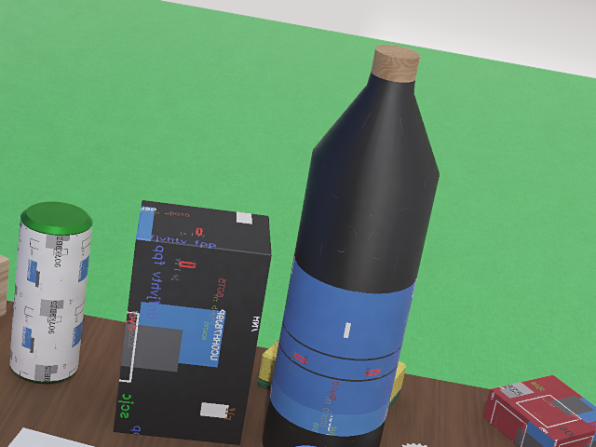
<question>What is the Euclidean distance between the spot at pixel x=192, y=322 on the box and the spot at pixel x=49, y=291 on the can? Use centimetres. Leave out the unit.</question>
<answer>11.8</answer>
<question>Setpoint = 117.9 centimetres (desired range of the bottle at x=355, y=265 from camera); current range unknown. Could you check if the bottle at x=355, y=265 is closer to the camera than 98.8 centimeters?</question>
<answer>yes</answer>
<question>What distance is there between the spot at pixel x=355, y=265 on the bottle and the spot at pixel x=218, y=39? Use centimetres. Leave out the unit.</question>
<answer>410.1</answer>
